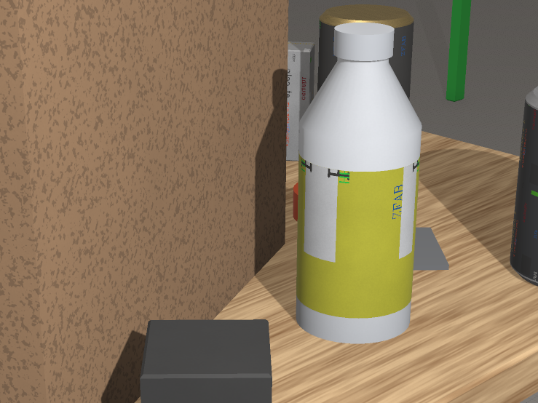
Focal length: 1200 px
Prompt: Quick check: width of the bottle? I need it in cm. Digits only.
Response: 6.2

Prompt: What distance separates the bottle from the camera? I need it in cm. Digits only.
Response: 60.7

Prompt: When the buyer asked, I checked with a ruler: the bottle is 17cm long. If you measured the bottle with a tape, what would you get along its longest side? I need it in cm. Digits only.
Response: 17

